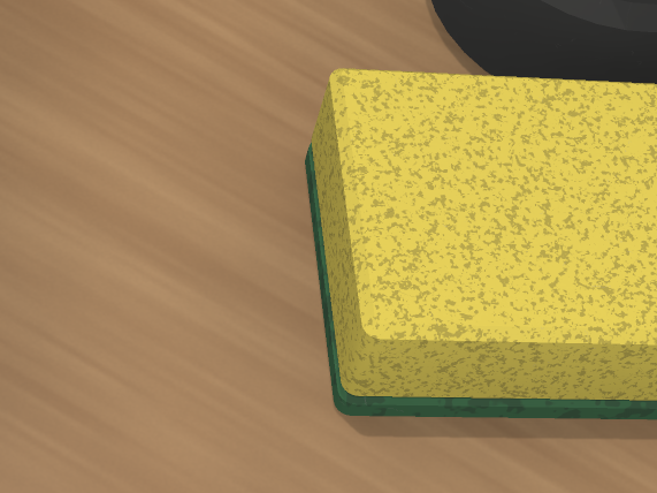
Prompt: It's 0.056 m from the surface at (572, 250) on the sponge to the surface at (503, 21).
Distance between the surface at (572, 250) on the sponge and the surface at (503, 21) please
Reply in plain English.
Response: 0.056 m

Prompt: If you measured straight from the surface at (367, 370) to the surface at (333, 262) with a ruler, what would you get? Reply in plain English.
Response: 0.023 m

